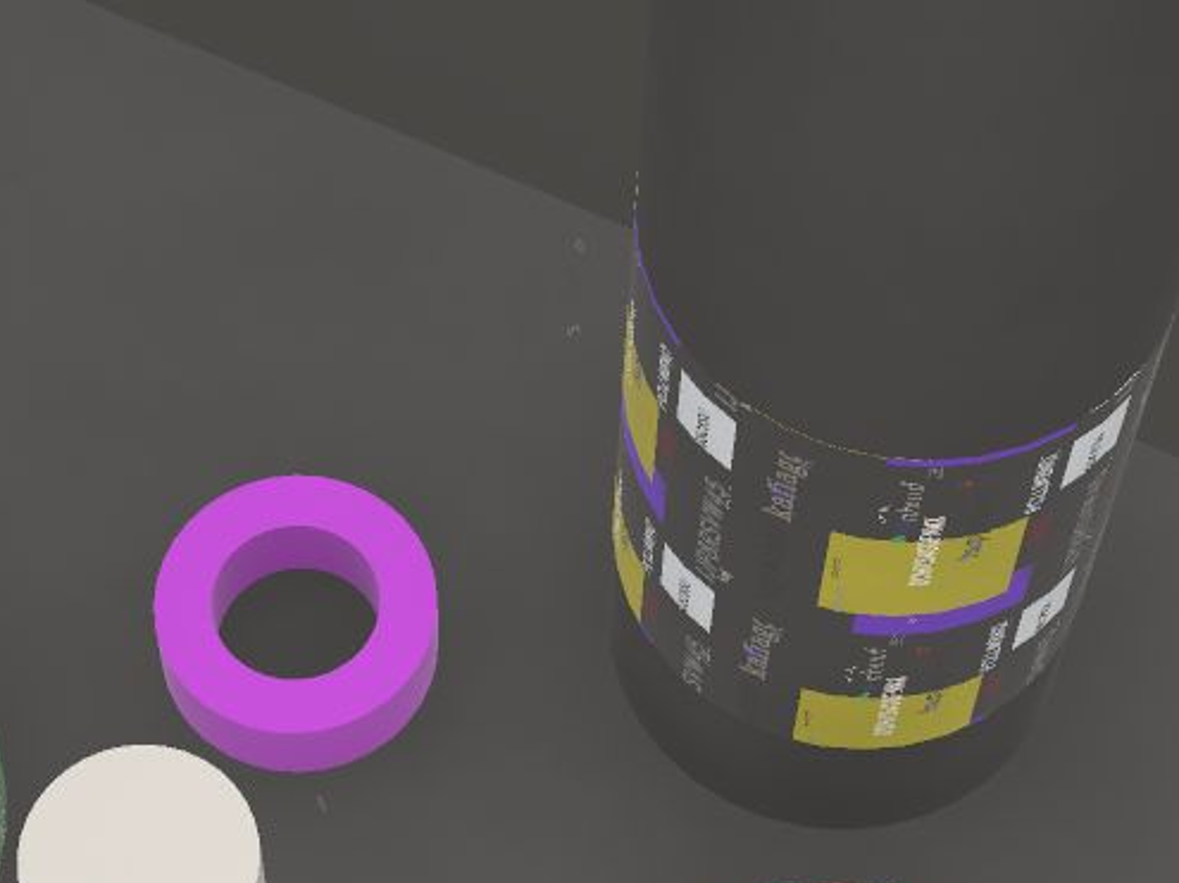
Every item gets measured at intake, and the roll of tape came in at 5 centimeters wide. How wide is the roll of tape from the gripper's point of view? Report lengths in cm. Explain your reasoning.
Physical size ≈ 5.0 cm, as given
No estimate is needed, so the answer is 5.0 cm.
